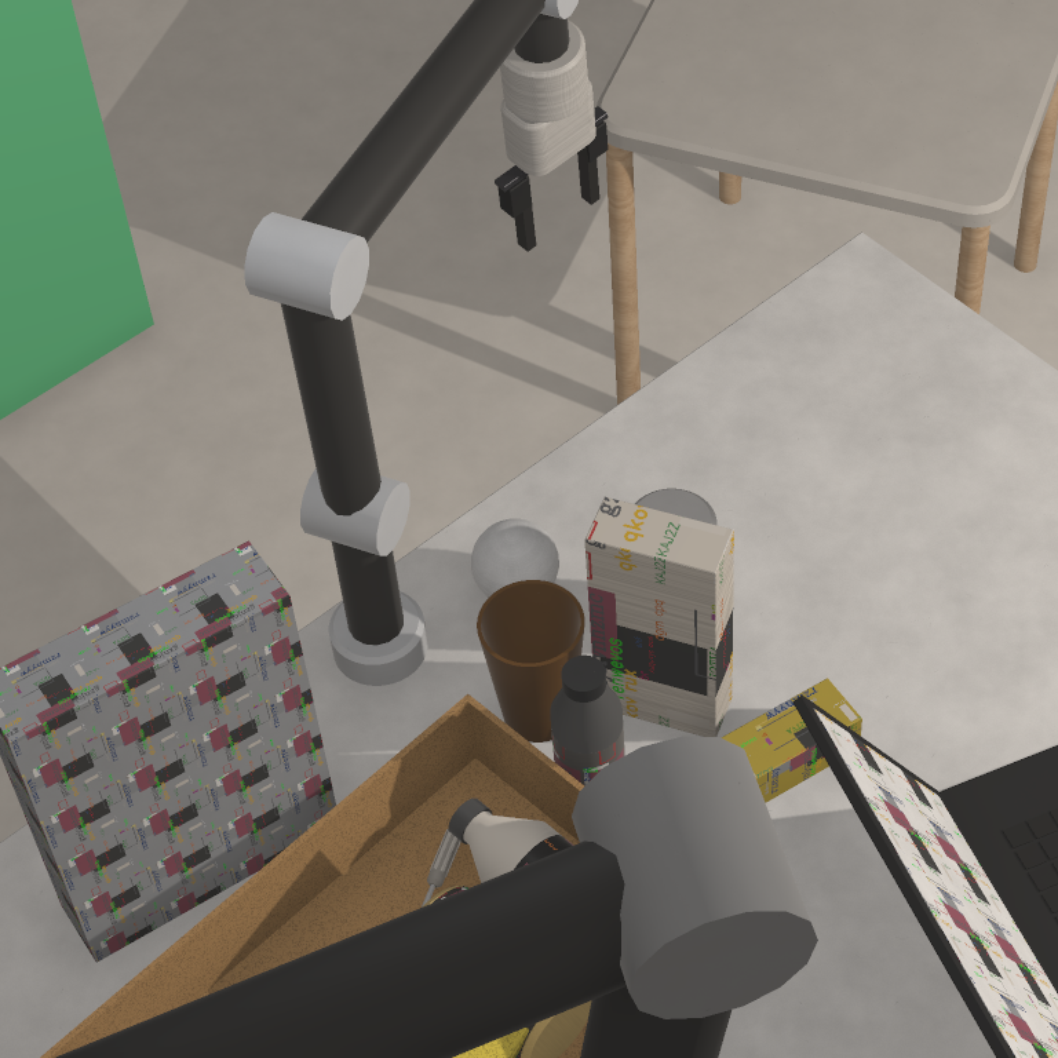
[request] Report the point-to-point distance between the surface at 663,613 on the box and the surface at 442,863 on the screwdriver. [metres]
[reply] 0.23 meters
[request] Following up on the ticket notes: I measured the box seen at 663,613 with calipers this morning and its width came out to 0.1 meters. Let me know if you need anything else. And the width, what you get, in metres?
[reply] 0.1 meters
